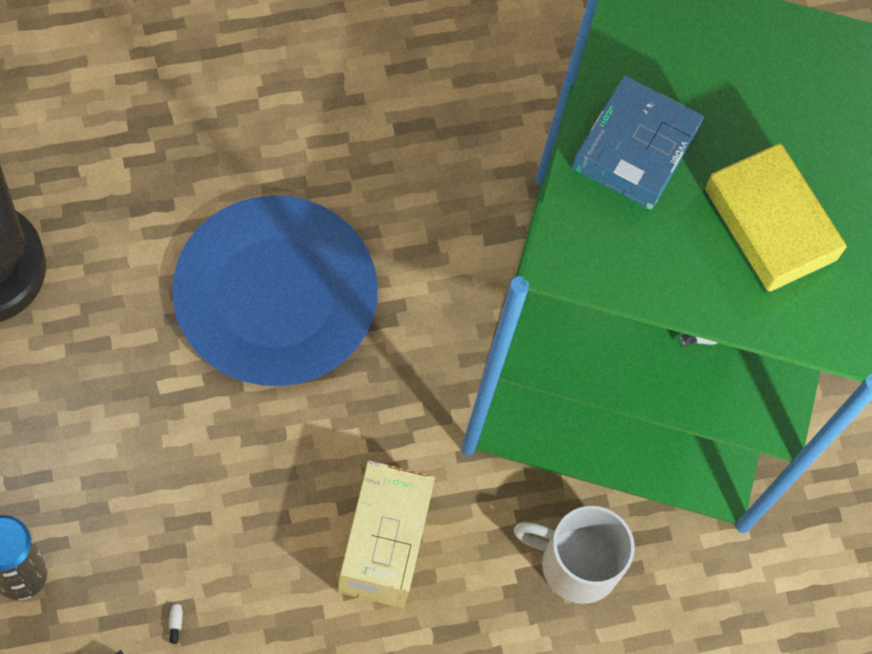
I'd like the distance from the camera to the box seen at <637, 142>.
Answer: About 1.47 m
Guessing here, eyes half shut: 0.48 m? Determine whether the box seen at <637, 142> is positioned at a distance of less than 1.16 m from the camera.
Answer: No
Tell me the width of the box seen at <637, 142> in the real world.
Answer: About 0.07 m
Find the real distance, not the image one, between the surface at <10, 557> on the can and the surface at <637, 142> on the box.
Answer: About 0.68 m
